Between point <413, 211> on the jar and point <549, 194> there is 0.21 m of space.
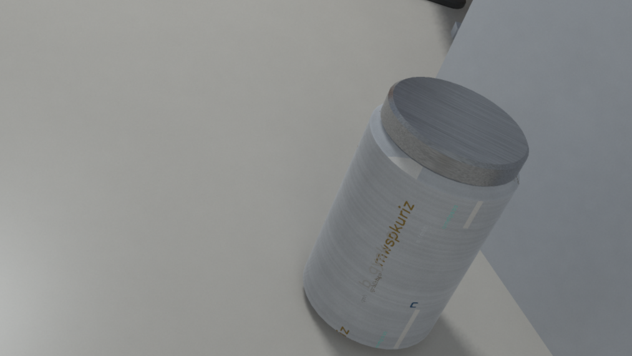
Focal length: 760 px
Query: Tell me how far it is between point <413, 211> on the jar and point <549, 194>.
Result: 0.21 m
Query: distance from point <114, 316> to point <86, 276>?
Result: 0.042 m
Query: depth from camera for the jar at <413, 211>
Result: 0.518 m
